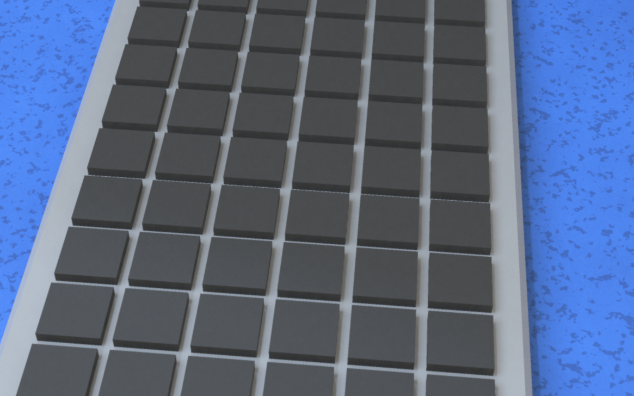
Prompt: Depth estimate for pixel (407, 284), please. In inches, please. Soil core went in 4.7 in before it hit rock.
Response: Roughly 11.5 in from the viewpoint.

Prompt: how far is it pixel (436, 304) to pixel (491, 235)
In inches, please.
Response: I get 1.2 in.

